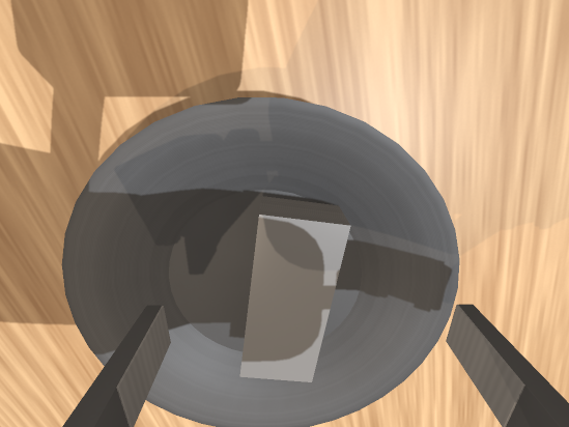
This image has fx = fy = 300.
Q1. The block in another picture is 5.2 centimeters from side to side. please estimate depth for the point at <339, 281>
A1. ~13.7 centimeters

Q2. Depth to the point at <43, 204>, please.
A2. ~12.4 centimeters

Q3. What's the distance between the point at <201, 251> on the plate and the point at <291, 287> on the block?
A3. ~4.4 centimeters

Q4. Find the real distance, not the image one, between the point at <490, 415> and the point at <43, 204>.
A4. ~26.5 centimeters

